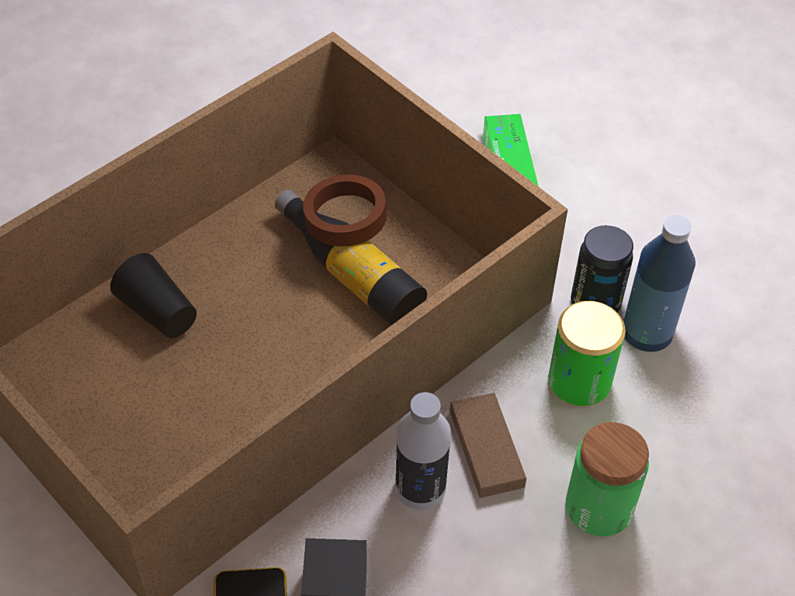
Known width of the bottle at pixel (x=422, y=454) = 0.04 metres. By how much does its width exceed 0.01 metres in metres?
0.03
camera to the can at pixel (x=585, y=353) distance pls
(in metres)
1.06
